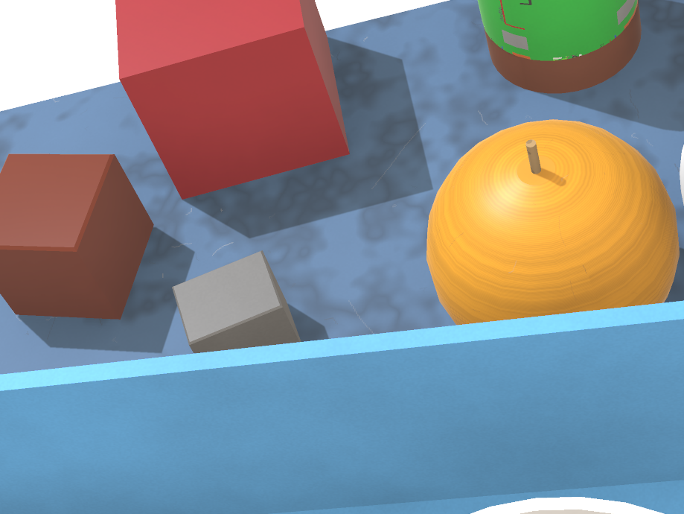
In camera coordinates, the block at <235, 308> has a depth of 15.2 in.
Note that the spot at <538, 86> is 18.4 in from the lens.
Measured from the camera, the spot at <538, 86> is 18.4 in away.
